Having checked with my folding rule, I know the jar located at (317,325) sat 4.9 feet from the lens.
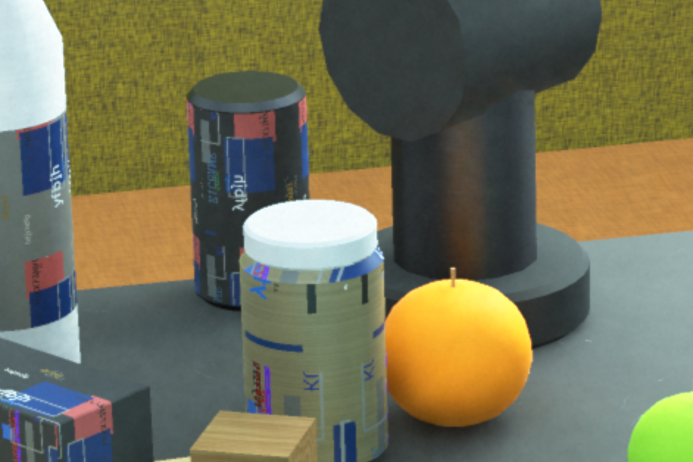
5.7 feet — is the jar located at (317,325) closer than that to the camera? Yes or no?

Yes.

